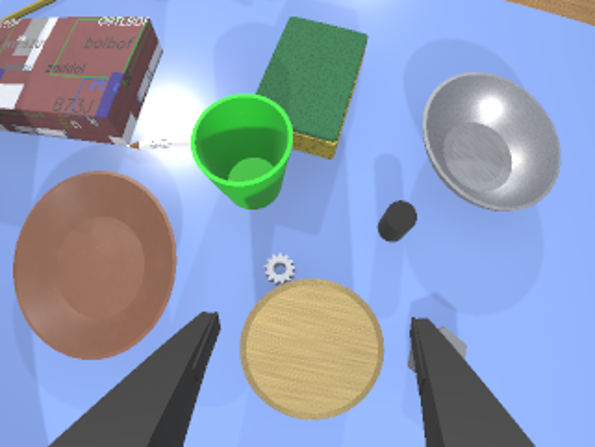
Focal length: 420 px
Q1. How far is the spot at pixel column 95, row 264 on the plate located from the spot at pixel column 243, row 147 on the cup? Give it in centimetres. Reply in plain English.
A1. It's about 15.7cm.

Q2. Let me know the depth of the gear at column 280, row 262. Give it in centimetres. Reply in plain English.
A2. Maybe 31.3cm.

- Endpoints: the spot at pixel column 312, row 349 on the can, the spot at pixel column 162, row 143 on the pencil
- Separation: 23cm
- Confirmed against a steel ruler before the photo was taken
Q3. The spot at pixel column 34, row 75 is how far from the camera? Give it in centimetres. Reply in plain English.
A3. It's 31.9cm away.

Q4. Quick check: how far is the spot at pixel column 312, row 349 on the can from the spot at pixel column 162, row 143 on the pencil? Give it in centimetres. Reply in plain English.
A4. That's given as 23cm.

